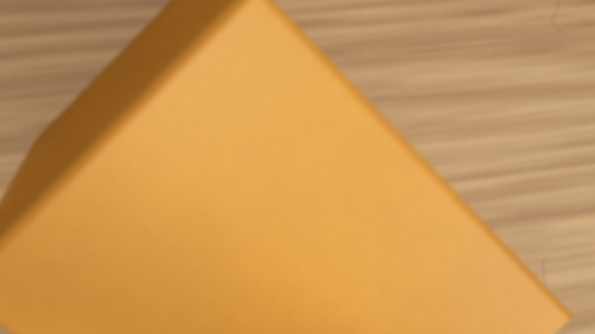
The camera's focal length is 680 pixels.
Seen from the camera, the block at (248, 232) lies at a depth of 6.8cm.
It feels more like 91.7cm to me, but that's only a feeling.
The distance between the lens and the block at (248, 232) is 6.8cm.
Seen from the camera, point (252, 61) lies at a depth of 6.2cm.
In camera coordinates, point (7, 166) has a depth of 11.1cm.
